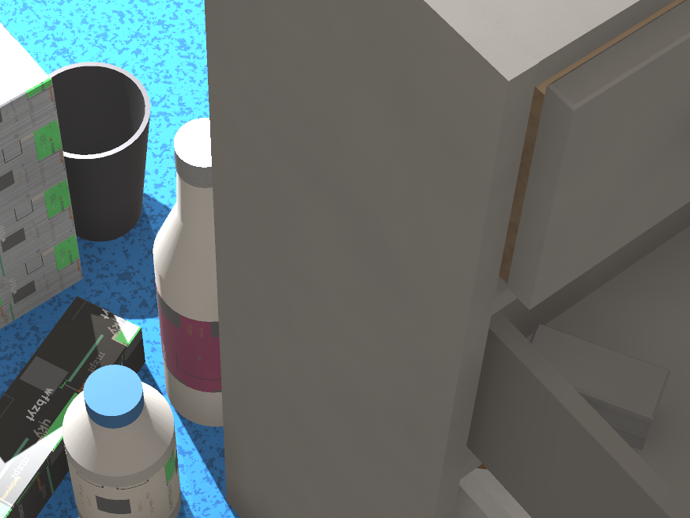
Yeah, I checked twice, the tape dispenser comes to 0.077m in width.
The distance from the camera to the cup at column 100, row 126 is 1.111m.
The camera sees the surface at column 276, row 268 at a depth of 0.765m.
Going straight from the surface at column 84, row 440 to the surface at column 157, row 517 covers 0.081m.
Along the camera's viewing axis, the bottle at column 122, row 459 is 0.932m out.
